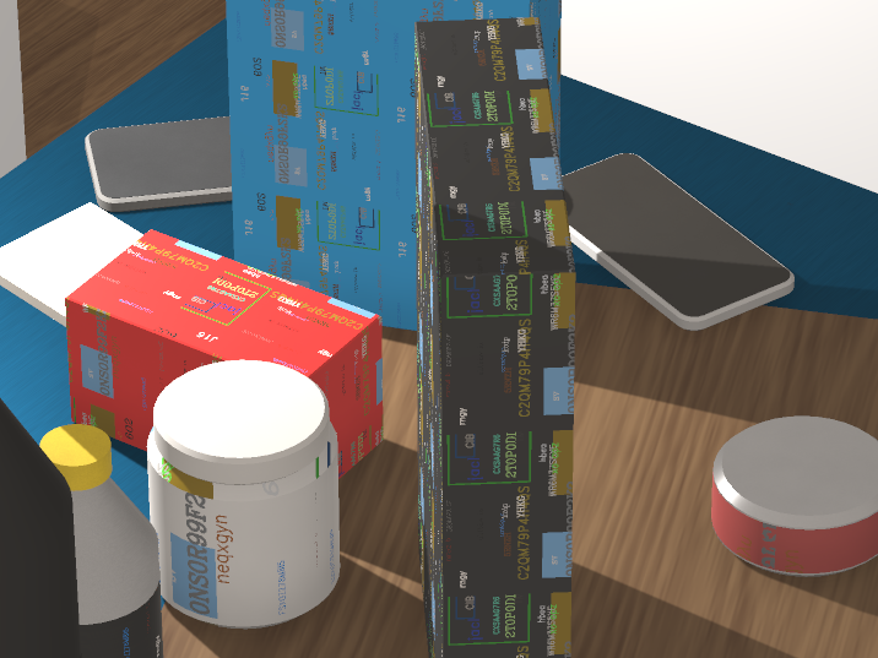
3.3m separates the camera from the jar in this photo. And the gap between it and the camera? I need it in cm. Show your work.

Distance from the camera ≈ 330.0 cm (as stated)
Answer: 330.0 cm
